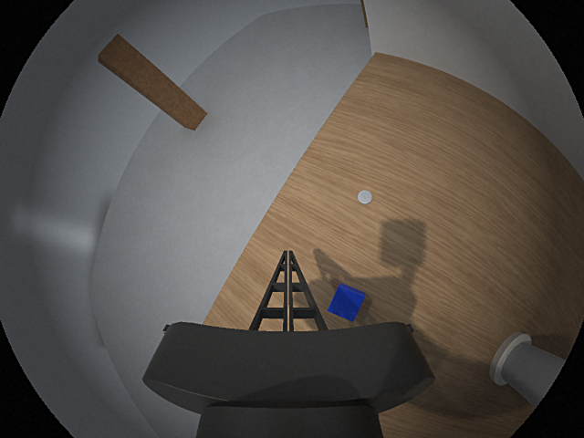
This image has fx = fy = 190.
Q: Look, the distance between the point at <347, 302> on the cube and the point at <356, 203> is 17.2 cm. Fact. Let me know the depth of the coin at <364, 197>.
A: 32.5 cm
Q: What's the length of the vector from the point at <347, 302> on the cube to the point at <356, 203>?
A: 17.2 cm
